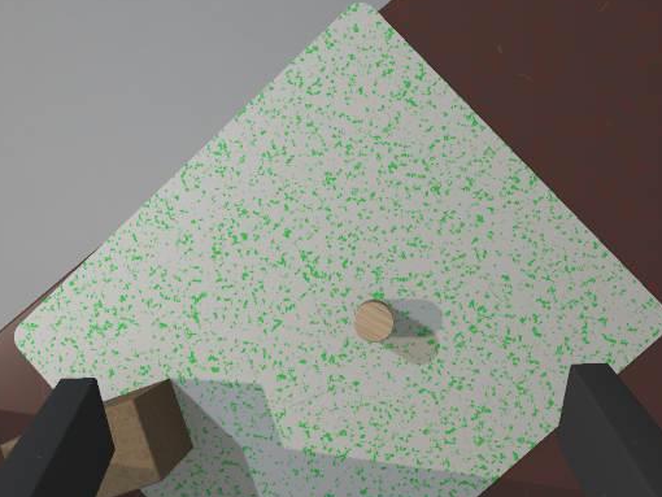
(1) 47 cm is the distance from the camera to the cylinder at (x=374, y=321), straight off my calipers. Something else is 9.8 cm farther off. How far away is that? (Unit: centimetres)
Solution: 56.8 cm
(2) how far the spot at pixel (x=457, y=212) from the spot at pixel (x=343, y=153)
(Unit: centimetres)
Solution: approx. 11.2 cm
